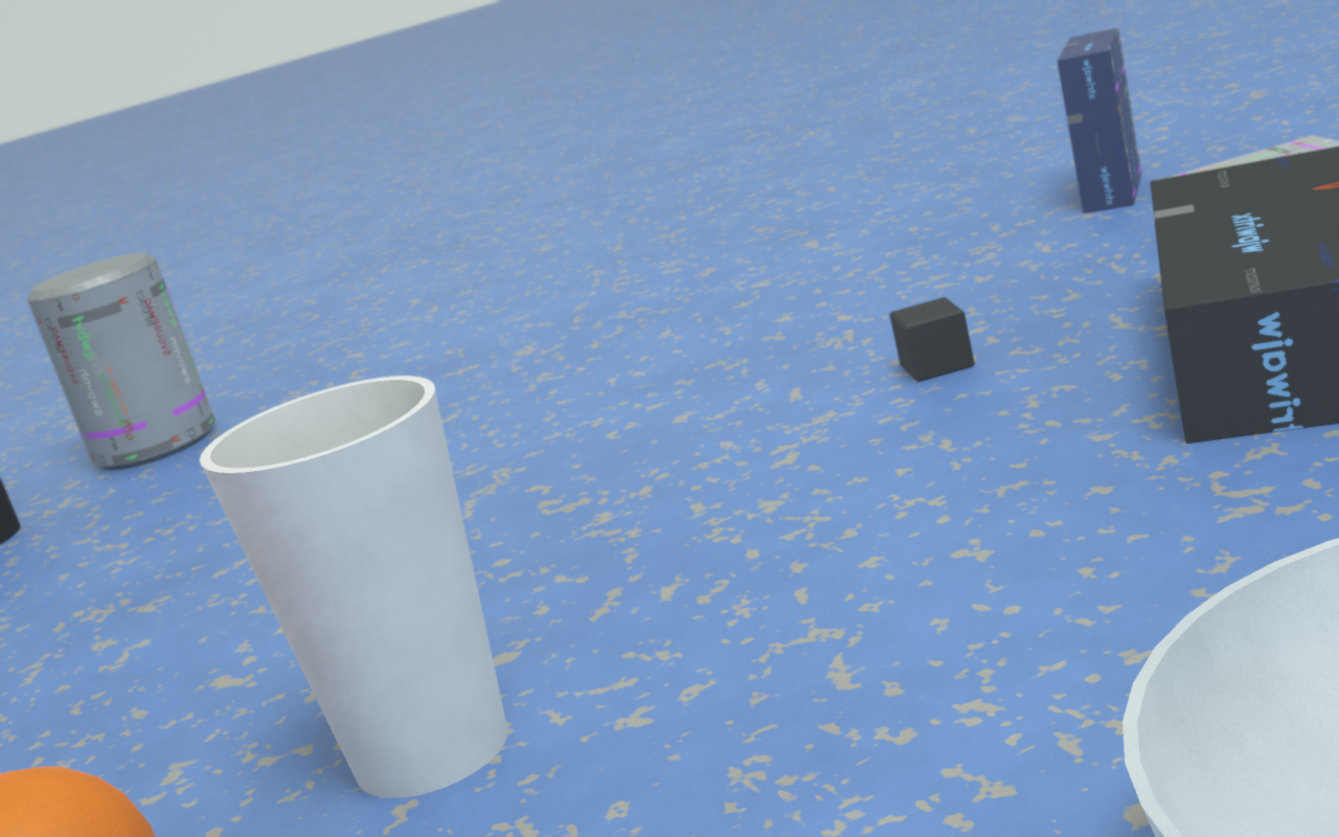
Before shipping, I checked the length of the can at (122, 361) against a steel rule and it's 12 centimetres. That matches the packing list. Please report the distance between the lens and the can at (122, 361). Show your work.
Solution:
Physical size = 12.0 cm, as given
Edges: (86, 265), (158, 459)
Size in the image = √((158 - 86)² + (459 - 265)²) = 207 px
Focal length ≈ 1590 px
Distance = focal length × physical size / size in the image = 1590 × 12.0 / 207 = 92.2 cm
